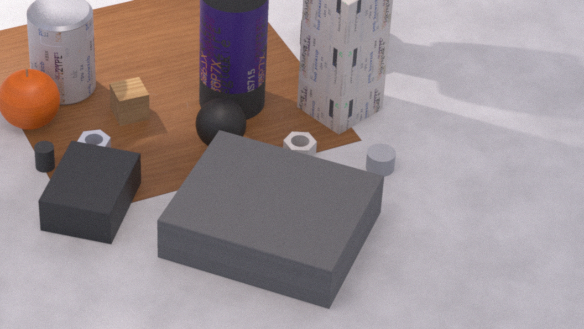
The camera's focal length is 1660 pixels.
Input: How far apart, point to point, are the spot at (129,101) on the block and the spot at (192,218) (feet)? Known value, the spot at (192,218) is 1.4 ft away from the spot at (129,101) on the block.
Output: 1.4 ft
